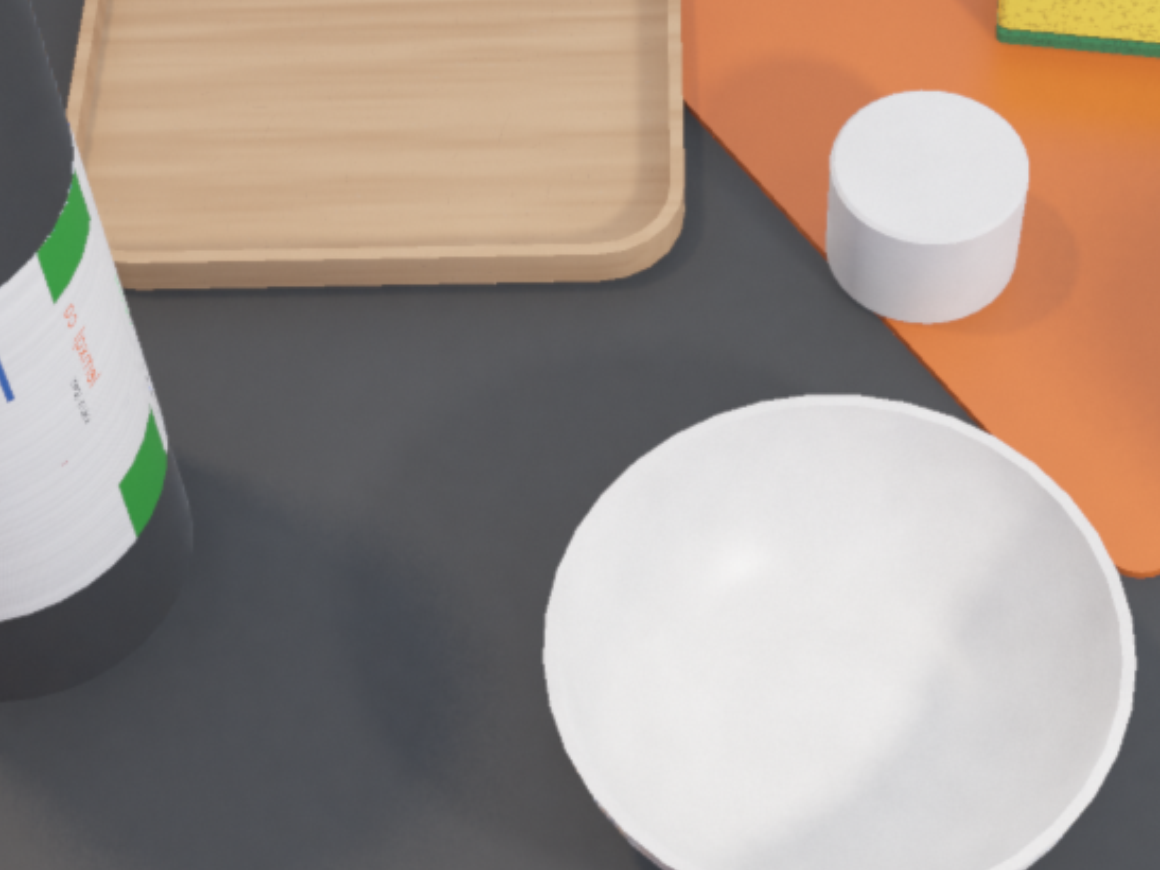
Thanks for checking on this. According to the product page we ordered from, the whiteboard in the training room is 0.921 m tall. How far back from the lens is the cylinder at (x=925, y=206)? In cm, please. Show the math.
Real size ≈ 5.2 cm
Endpoints: (830, 201), (1022, 212)
Size in the image = sqrt((1022 - 830)^2 + (212 - 201)^2) = 192 px
Focal length ≈ 2550 px
Distance from the camera = focal length * real size / size in the image = 2550 * 5.2 / 192 = 69.1 cm
